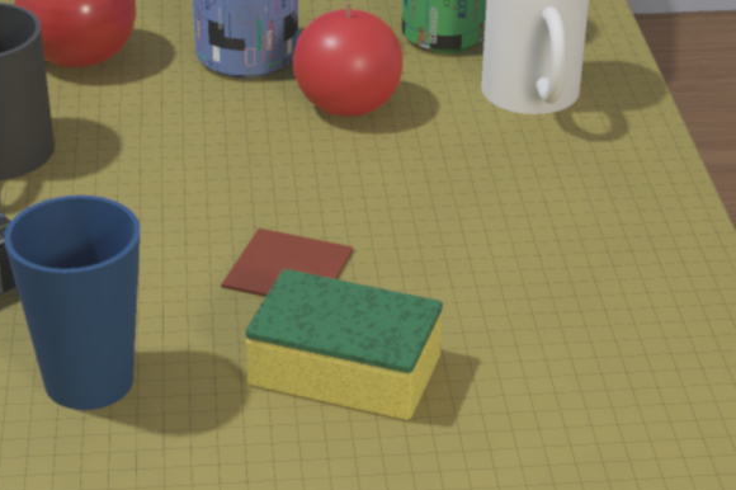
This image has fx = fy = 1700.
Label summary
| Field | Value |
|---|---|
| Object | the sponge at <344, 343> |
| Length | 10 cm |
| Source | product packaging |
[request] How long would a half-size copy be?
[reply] 5 cm
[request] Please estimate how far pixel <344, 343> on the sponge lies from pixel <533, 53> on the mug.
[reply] 31 cm
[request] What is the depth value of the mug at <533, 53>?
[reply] 109 cm
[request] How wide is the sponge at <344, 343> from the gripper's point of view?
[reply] 7 cm
